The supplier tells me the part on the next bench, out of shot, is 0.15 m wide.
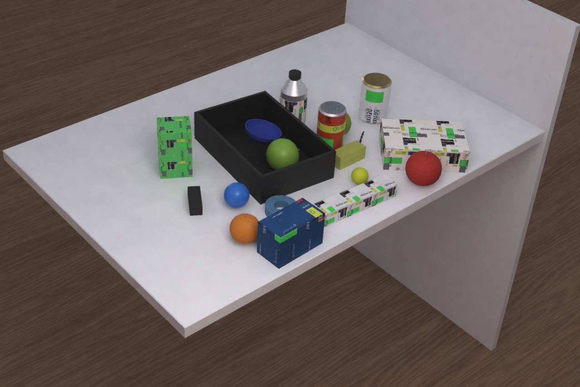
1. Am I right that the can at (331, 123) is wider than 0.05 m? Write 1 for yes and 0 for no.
1
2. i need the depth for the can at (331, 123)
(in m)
2.14 m
